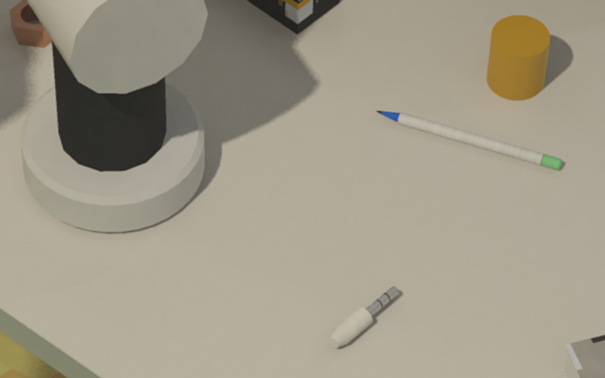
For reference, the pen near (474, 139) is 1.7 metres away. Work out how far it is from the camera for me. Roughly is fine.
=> 1.7 metres, going by the figure you gave.
